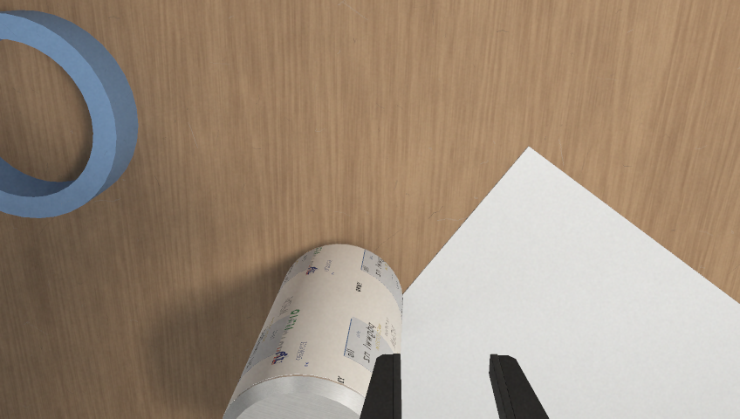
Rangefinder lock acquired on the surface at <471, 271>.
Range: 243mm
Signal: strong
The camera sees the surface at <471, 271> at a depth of 243mm.
